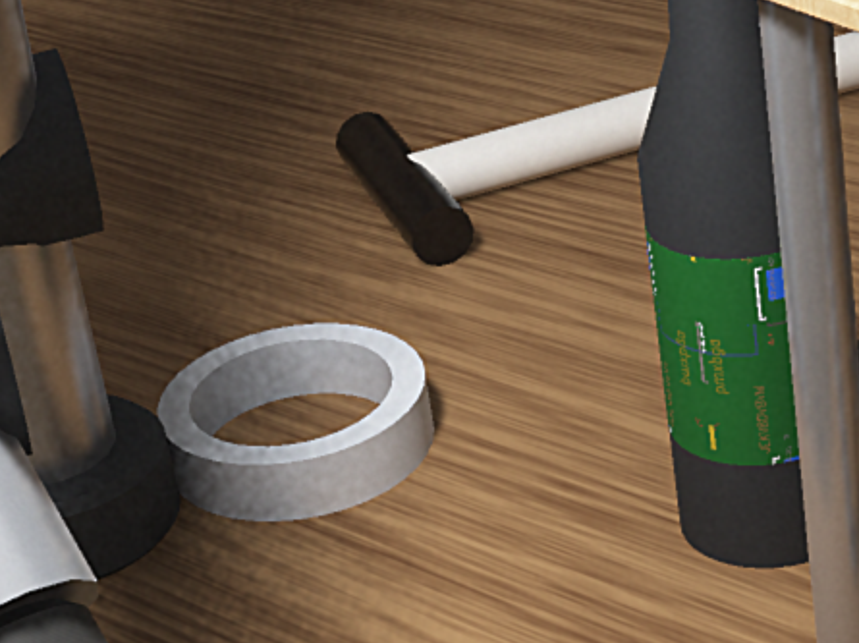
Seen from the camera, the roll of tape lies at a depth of 933 millimetres.
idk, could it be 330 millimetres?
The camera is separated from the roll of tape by 933 millimetres.
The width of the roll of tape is 95 millimetres.
